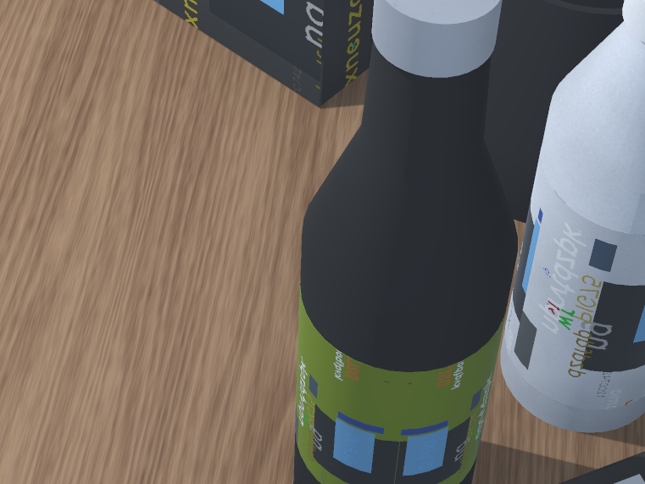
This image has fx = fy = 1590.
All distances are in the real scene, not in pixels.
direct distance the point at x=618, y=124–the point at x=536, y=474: 0.149 m
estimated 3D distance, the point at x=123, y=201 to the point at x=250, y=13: 0.096 m
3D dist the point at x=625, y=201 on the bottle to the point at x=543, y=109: 0.114 m
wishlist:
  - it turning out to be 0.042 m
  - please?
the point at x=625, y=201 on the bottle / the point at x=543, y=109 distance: 0.114 m
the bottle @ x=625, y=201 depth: 0.468 m
